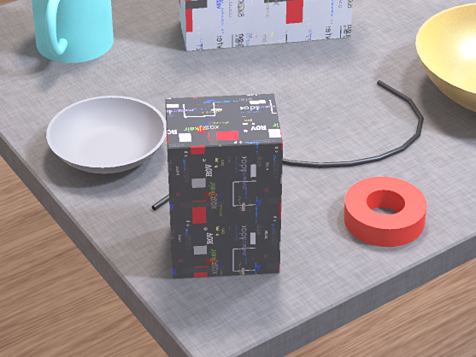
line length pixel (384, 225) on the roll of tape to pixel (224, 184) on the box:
15 cm.
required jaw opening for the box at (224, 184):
8 cm.
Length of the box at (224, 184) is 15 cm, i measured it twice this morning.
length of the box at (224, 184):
15 cm.
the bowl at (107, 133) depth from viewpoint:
117 cm.
